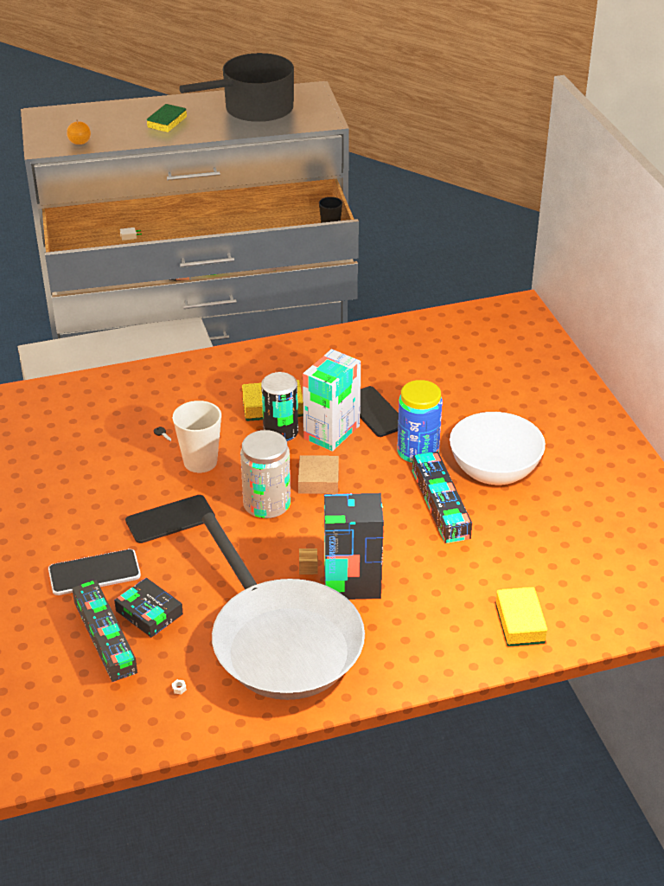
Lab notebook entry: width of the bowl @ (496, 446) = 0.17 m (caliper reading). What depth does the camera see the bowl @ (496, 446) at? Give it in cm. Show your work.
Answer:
Actual span ≈ 17.0 cm (your figure)
Opposite edges: (451, 448), (544, 448)
Span in the image = 544 − 451 = 93 px
Focal length ≈ 1400 px
Distance from the camera = focal length × actual span / span in the image = 1400 × 17.0 / 93 = 255.9 cm
